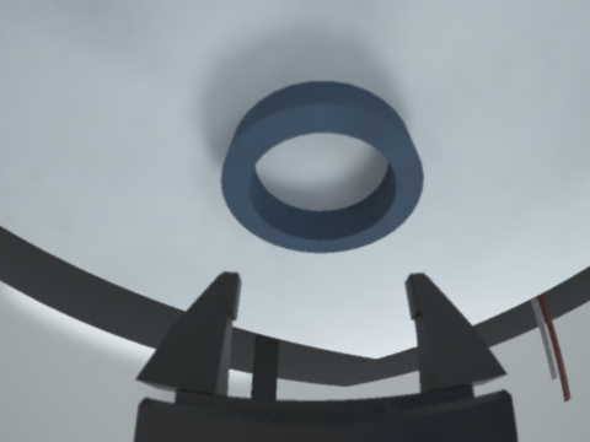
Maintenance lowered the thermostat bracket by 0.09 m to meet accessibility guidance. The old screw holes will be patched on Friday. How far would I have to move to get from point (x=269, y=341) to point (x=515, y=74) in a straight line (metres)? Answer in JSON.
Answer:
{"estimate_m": 2.712}
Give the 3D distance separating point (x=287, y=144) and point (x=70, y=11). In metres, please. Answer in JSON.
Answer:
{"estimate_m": 0.139}
